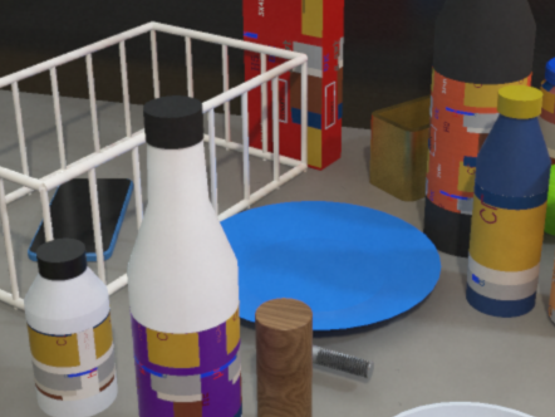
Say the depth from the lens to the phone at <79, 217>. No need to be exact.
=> 88 centimetres
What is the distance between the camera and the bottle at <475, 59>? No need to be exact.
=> 75 centimetres
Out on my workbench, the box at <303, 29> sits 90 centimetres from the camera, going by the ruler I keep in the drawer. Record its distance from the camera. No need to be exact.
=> 90 centimetres
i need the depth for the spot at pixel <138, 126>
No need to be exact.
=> 105 centimetres
